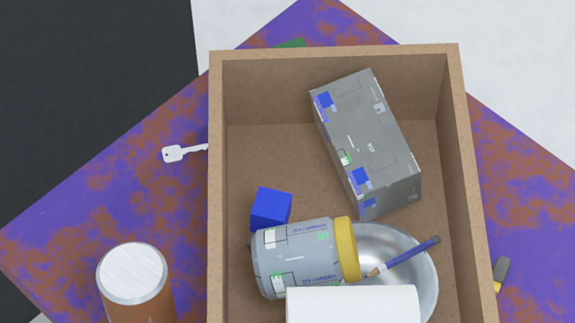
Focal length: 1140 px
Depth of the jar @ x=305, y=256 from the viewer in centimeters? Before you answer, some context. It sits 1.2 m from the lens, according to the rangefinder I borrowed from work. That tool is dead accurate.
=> 120
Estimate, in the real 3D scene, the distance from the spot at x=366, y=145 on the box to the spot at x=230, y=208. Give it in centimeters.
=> 20.8
